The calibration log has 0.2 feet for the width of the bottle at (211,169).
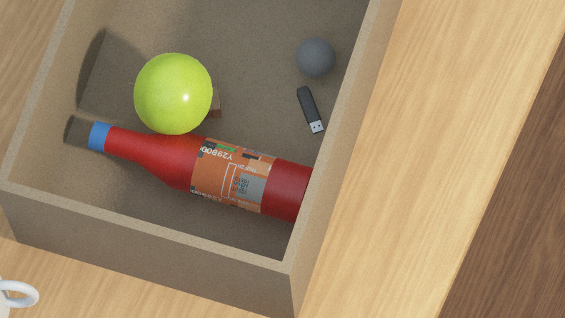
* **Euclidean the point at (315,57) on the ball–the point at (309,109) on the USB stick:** 0.2 feet
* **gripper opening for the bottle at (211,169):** 0.2 feet
